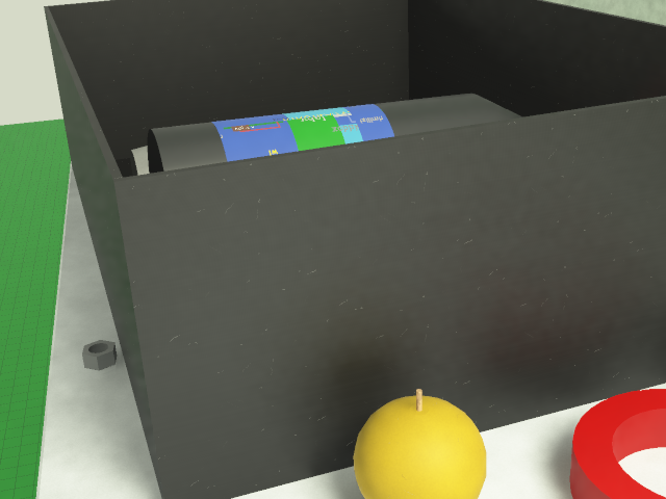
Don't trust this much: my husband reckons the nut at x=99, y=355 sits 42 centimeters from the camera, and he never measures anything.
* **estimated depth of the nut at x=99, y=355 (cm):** 54.6
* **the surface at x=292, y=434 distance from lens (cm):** 42.8
